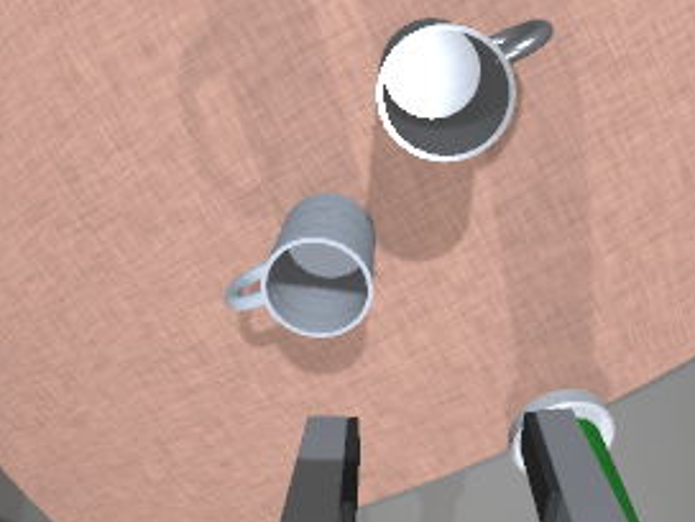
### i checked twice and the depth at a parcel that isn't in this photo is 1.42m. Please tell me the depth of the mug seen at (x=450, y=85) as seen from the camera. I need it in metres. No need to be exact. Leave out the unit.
0.37

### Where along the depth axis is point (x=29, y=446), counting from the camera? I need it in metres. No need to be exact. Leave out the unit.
0.54

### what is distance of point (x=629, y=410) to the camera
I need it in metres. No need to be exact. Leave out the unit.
1.47

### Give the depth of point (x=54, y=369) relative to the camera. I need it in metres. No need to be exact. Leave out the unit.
0.49

